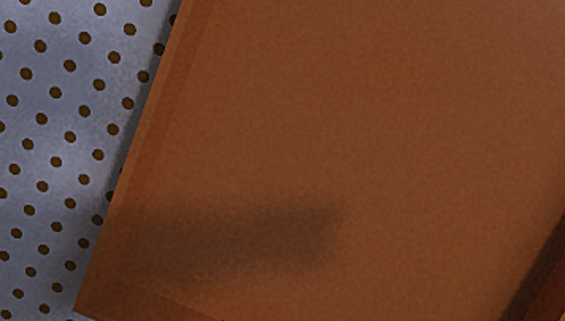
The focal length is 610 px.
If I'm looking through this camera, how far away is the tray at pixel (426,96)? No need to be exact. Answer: The tray at pixel (426,96) sits about 25 cm away.
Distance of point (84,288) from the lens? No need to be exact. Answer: I'd estimate 27 cm.
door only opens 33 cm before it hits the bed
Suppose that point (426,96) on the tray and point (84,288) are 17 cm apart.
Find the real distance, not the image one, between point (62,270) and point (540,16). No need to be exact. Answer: It comes to 25 cm.
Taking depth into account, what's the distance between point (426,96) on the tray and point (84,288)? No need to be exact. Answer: I get 17 cm.
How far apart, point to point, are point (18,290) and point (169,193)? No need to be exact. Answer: It comes to 10 cm.
